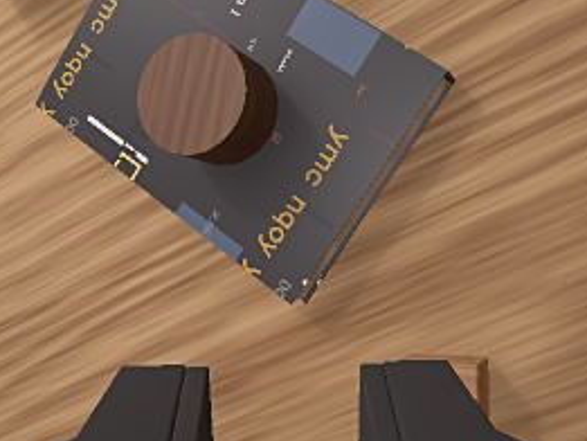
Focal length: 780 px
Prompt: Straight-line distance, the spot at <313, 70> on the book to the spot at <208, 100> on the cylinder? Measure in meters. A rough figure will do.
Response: 0.05 m

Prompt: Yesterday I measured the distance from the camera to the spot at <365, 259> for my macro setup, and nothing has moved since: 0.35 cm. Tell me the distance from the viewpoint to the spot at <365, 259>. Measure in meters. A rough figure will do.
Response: About 0.35 m, going by the photo. Is 0.35 cm a typo?

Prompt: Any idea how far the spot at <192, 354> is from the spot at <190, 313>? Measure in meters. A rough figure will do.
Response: 0.02 m

